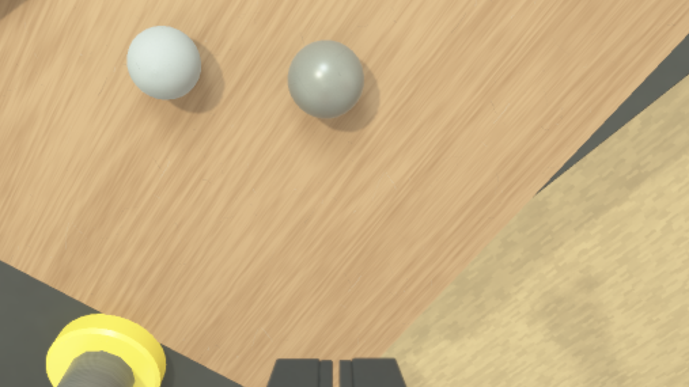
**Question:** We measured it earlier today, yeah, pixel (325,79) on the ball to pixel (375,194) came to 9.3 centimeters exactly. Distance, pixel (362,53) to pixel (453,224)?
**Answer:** 11.9 centimeters.

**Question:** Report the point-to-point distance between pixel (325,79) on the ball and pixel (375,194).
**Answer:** 9.3 centimeters.

